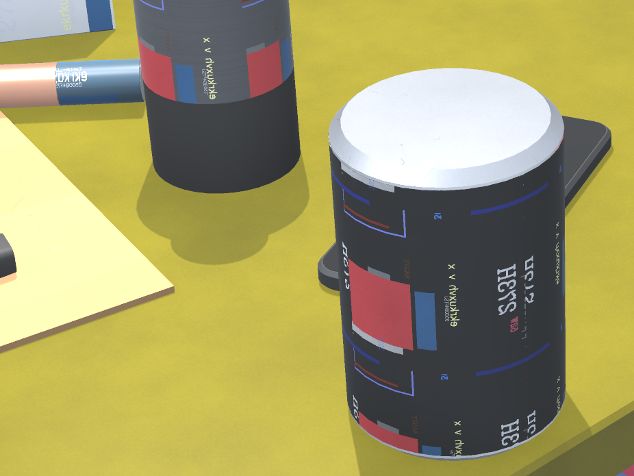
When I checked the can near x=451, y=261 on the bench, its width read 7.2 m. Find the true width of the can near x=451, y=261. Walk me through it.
7.2 m can't be right, so I'll go by the picture.
Depth ≈ 71.0 cm
Edge pixels: (338, 267), (564, 261)
Size in the image = √((564 - 338)² + (267 - 261)²) = 226 px
Focal length ≈ 2220 px
Real size = depth × size in the image / focal length = 71.0 × 226 / 2220 = 7.2 cm
